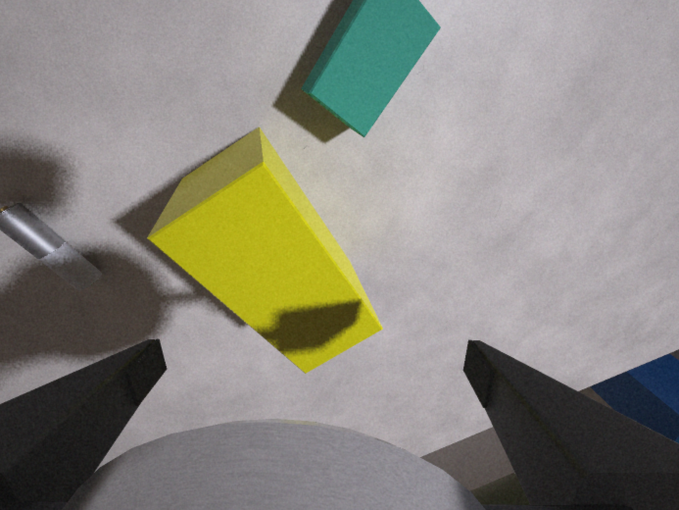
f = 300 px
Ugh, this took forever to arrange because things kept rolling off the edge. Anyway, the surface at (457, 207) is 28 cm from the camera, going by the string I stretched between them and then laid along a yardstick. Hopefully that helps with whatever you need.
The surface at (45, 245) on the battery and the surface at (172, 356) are 14 cm apart.
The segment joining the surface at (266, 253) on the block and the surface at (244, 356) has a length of 20 cm.
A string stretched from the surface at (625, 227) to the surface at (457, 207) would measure 23 cm.
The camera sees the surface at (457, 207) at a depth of 28 cm.
